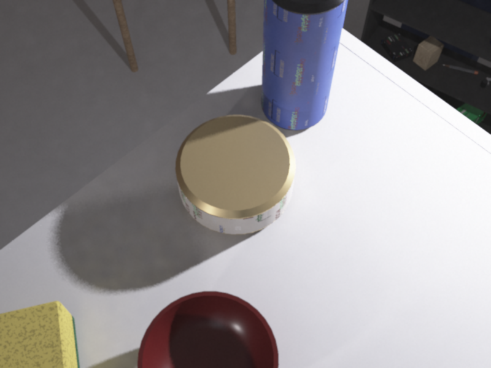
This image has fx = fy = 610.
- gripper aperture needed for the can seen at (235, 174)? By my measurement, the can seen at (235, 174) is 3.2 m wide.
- About 3.2 inches, going by the photo. Is 3.2 m a typo?
